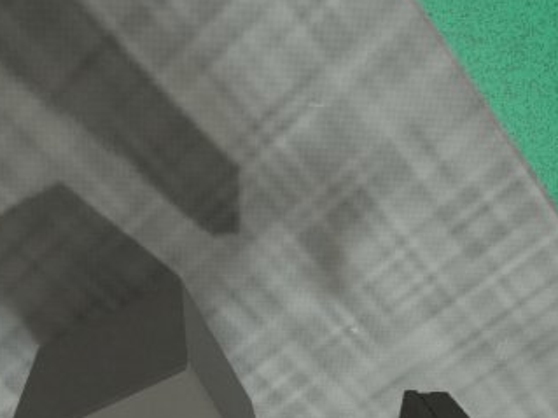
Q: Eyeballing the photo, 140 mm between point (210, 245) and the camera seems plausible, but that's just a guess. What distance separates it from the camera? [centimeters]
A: 15 cm
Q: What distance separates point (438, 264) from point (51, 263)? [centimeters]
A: 9.9 cm
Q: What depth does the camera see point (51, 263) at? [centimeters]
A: 14.3 cm
